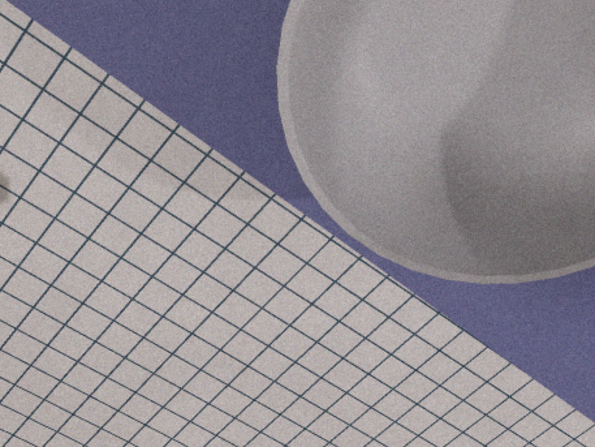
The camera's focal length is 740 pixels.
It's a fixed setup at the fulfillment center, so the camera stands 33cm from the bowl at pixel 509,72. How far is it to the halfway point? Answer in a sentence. It works out to 16.5cm.
